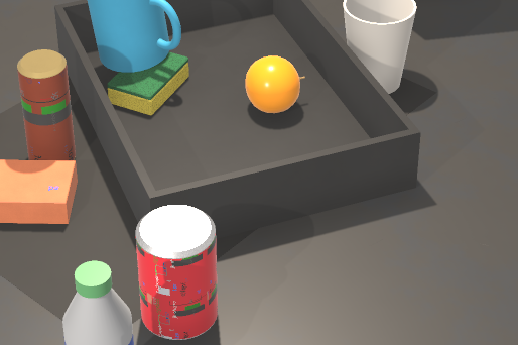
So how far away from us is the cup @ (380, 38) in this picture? 1458 mm or so.
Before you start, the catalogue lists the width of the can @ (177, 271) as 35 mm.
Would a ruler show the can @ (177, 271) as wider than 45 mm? No
